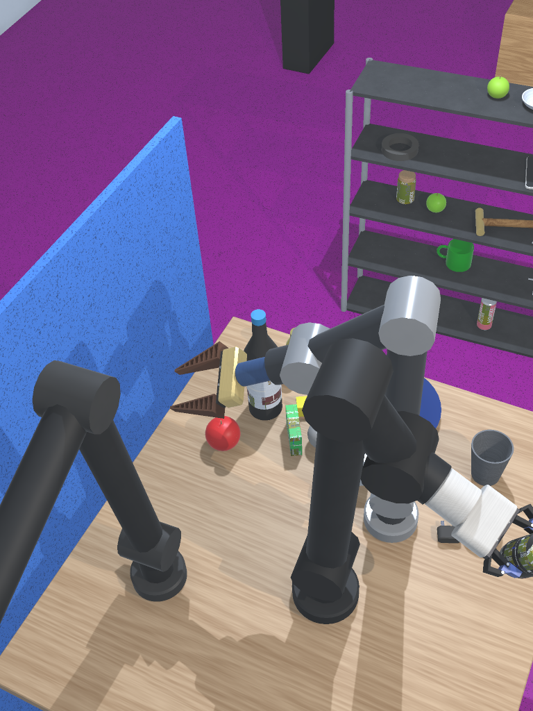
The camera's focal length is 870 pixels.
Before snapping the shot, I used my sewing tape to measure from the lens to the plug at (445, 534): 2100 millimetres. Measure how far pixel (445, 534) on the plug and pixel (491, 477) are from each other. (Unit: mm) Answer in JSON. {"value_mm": 195}
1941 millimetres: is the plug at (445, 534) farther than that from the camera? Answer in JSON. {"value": true}
